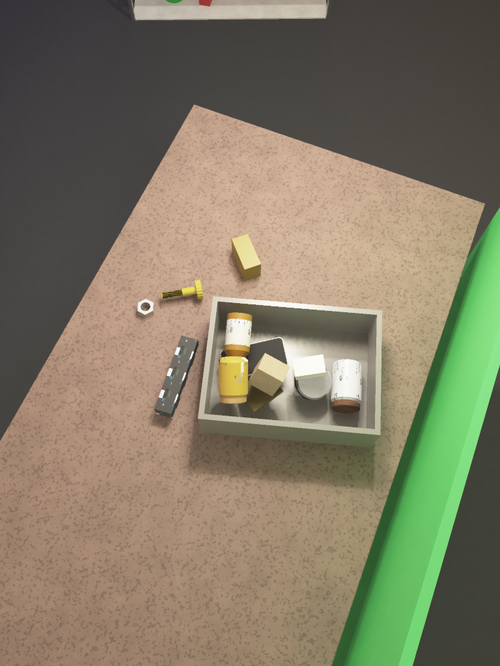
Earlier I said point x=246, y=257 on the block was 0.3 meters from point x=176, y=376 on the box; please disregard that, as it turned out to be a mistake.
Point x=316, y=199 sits 1.8 meters from the camera.
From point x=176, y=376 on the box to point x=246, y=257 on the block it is 0.4 meters.
